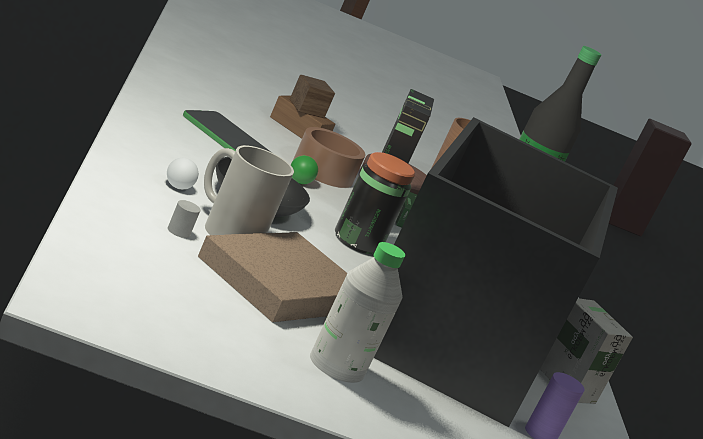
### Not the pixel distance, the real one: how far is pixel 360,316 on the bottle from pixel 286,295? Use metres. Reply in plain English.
0.12m

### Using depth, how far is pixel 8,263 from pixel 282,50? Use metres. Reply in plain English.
My estimate is 0.89m.

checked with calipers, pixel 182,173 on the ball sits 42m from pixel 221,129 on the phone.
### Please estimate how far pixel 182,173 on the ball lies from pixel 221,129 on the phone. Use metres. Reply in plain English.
42m can't be right. It looks like about 0.27m.

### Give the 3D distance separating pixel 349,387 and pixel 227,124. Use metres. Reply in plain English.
Around 0.66m.

